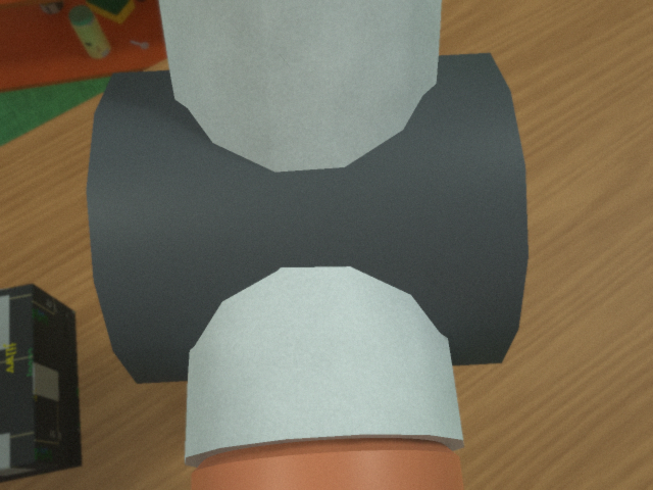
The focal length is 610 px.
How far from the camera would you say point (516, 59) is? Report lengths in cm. ~56.3cm
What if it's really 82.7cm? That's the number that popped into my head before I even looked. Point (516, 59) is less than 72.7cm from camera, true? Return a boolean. true
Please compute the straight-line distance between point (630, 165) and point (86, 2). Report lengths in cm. ~162.2cm
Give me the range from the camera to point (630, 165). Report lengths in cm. ~52.1cm
